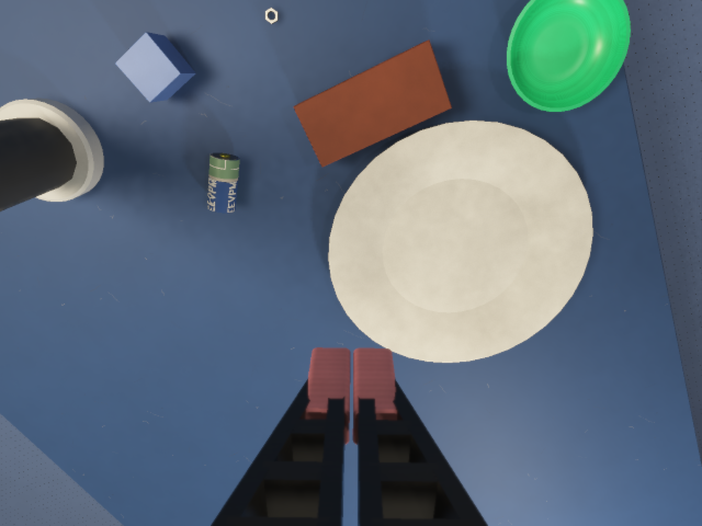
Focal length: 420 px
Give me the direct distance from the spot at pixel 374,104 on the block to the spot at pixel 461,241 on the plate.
6 in
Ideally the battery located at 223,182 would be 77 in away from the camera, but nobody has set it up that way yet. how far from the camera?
15 in
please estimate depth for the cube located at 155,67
13 in
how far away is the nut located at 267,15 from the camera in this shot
13 in
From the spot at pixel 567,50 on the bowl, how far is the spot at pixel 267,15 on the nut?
10 in
